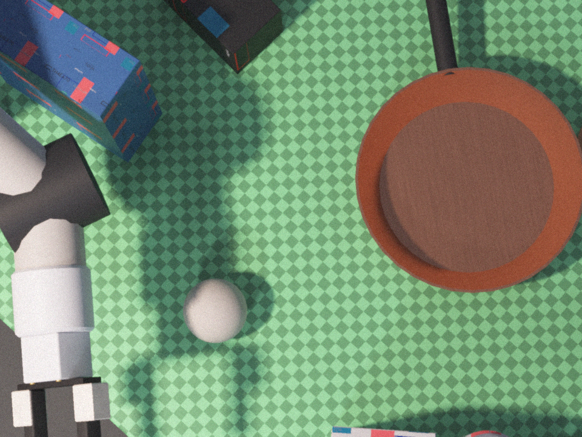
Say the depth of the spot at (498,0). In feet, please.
5 ft
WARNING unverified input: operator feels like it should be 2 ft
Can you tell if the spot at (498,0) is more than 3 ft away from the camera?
yep
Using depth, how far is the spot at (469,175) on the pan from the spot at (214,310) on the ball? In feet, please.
1 ft
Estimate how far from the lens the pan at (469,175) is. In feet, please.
5 ft
